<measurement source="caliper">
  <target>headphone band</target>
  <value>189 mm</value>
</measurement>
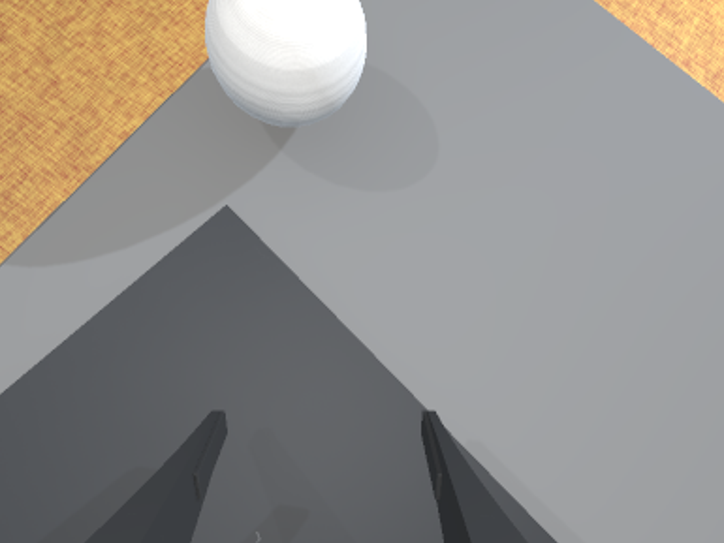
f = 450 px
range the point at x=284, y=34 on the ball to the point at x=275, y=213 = 64 mm
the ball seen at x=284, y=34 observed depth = 139 mm
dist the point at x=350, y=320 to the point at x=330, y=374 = 23 mm
